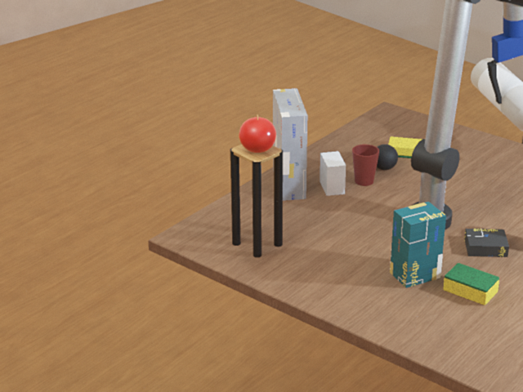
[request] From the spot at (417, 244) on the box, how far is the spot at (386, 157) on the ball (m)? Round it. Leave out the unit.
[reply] 0.5
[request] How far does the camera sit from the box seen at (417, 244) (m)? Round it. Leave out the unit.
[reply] 2.2
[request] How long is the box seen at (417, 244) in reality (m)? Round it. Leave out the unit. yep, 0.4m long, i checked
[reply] 0.4
